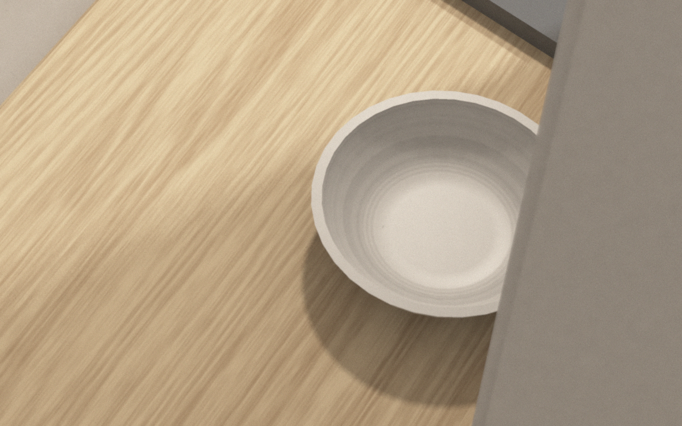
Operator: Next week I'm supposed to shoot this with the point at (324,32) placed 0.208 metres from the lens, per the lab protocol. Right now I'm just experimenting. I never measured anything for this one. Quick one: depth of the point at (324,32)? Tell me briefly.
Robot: 0.55 metres or so.
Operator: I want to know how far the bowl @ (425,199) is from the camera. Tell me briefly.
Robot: Maybe 0.512 metres.
